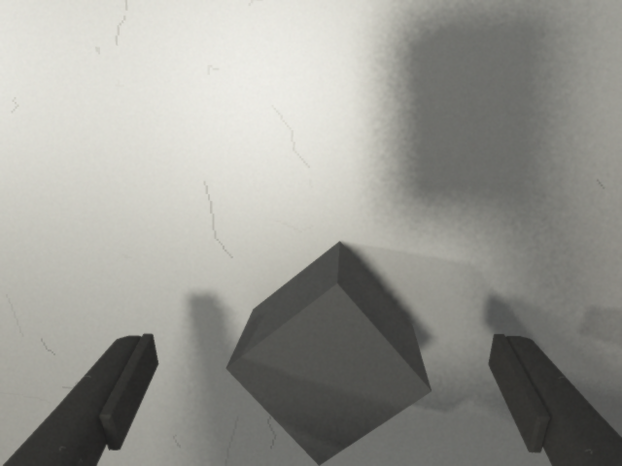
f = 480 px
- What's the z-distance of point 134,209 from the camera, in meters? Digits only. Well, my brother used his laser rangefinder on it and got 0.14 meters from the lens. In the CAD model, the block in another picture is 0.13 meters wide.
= 0.14
